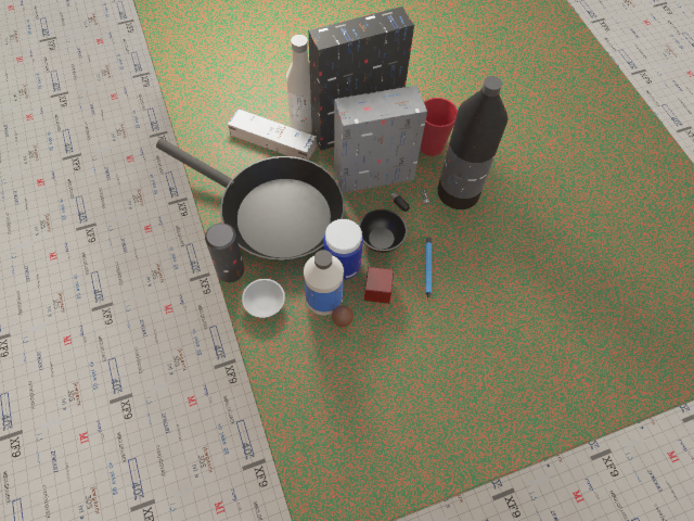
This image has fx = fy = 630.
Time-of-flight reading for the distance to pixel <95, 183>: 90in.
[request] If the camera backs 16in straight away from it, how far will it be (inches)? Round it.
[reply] 106in
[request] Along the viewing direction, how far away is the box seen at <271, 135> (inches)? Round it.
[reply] 49in
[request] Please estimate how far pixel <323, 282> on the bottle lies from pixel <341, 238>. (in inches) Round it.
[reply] 4in
